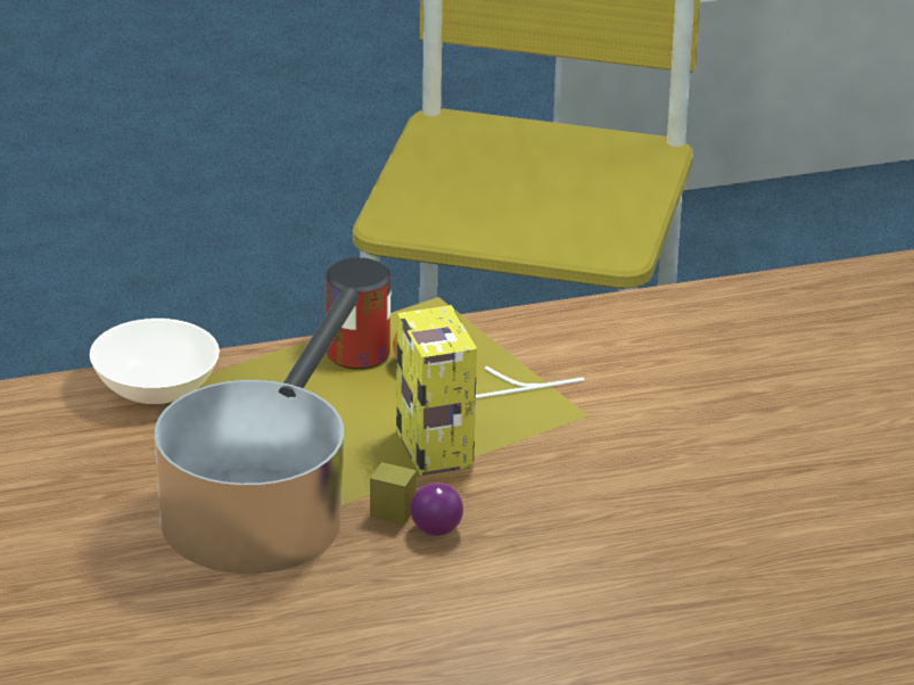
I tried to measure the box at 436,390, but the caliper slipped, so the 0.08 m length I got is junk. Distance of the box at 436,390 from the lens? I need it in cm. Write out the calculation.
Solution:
Actual size ~ 18.0 cm
Opposite edges: (435, 473), (437, 308)
Size in pixels = sqrt((437 - 435)**2 + (473 - 308)**2) = 165 px
Focal length ~ 3360 px
Distance from the camera = focal length * actual size / size in pixels = 3360 * 18.0 / 165 = 366.5 cm
